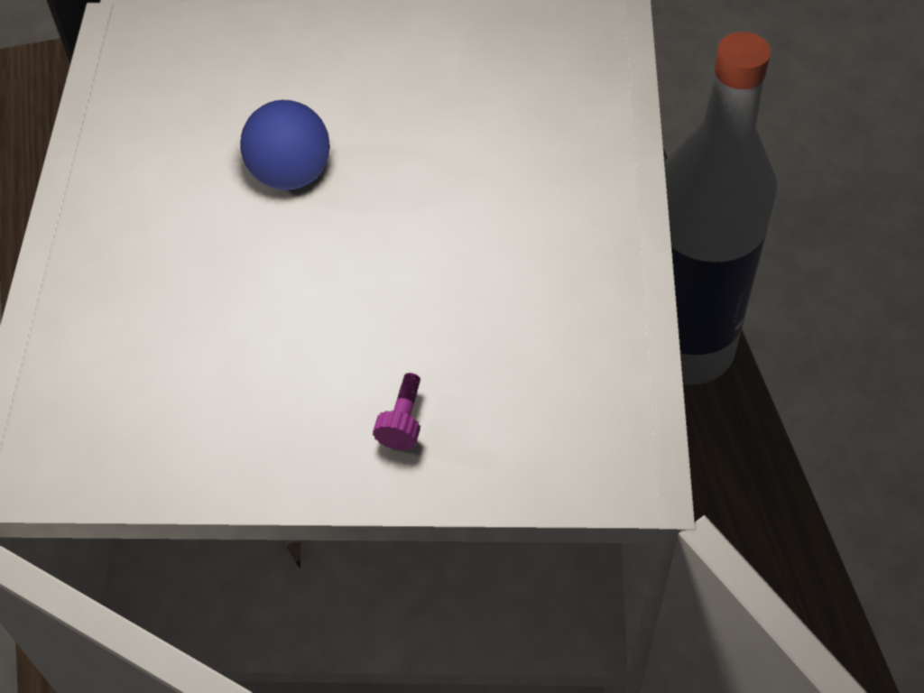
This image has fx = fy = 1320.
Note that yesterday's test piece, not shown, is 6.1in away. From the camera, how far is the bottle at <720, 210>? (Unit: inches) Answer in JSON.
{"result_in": 32.8}

